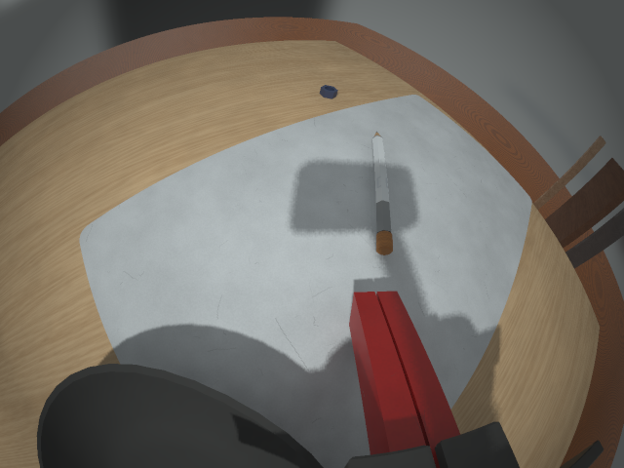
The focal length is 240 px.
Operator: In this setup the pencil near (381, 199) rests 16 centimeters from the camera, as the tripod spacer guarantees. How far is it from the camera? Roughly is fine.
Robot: 16 centimeters
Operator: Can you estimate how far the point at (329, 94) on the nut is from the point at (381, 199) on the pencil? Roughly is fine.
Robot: around 15 centimeters
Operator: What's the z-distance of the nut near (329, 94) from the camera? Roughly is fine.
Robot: around 23 centimeters
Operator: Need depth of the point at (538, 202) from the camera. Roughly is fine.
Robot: around 144 centimeters
